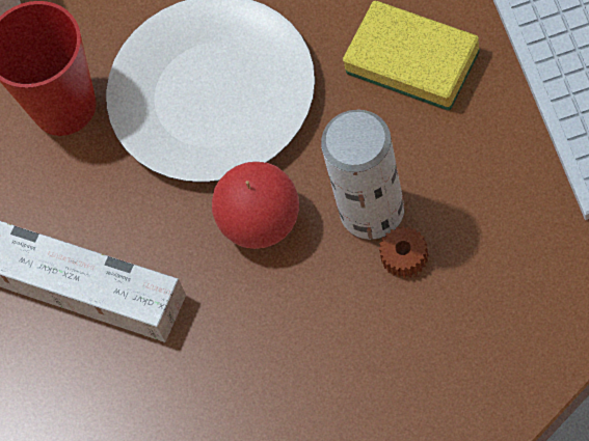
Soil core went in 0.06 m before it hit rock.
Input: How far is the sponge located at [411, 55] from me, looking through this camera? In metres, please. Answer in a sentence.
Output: The distance from the camera to the sponge located at [411, 55] is 1.65 m.
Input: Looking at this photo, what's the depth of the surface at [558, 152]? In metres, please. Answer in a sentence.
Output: The surface at [558, 152] has a depth from the camera of 1.61 m.
